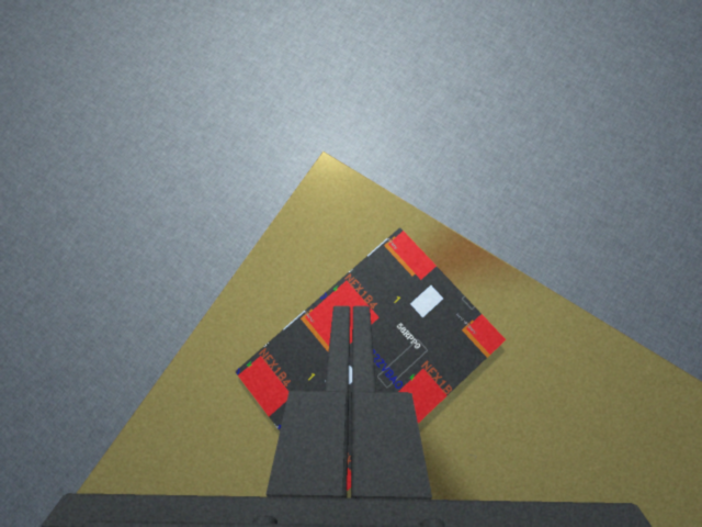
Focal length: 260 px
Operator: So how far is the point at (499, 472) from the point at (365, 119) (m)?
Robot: approximately 1.17 metres
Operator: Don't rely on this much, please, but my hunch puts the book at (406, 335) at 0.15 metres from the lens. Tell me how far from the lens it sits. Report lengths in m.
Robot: approximately 0.26 metres
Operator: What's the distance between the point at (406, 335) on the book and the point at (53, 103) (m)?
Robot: approximately 1.82 metres
